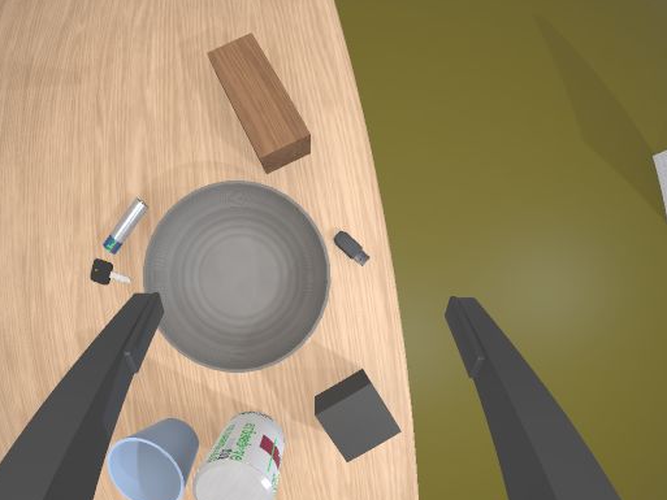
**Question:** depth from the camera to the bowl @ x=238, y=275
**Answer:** 36.5 cm

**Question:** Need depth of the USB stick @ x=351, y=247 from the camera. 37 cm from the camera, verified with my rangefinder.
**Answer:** 37 cm

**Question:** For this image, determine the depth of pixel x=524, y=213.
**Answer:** 107.2 cm

